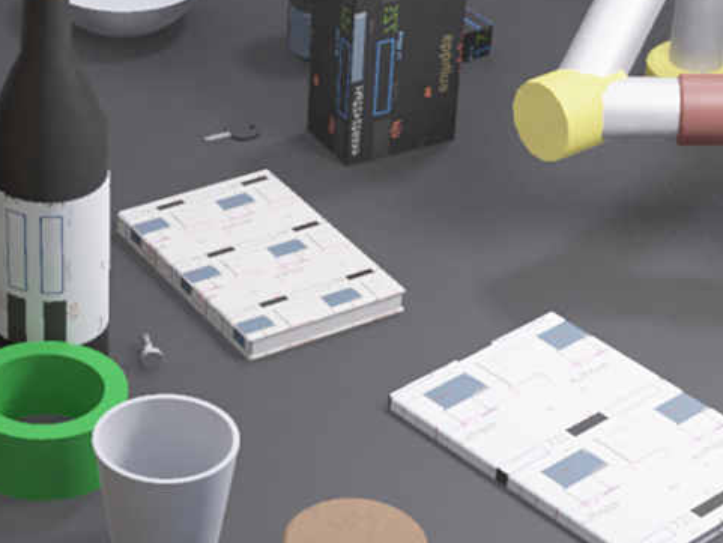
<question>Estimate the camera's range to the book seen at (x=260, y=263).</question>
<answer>1.84 metres</answer>
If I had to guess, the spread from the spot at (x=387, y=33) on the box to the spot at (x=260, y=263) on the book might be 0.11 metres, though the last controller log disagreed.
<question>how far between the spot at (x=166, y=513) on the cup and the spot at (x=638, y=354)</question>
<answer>0.42 metres</answer>
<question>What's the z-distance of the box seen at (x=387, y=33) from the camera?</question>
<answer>1.94 metres</answer>
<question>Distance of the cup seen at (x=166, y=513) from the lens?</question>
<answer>1.53 metres</answer>
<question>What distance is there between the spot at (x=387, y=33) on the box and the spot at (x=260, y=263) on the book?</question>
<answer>0.21 metres</answer>
